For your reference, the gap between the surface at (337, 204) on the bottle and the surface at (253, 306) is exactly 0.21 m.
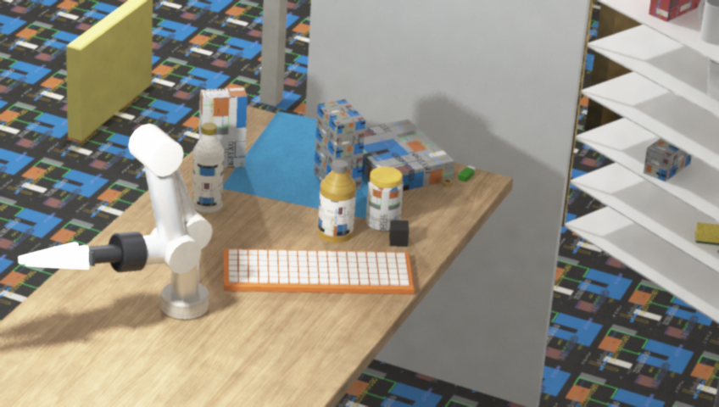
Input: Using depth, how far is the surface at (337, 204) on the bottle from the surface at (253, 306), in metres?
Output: 0.21 m
